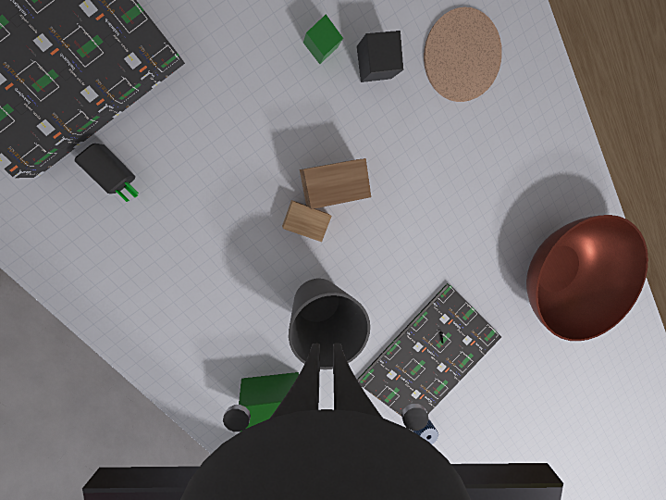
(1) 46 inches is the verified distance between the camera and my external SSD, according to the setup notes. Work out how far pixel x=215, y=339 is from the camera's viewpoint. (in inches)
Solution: 17 inches
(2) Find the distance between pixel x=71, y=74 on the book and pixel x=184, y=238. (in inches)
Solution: 7 inches
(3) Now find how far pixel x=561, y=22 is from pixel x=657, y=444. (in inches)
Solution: 53 inches
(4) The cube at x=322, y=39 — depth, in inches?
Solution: 13 inches
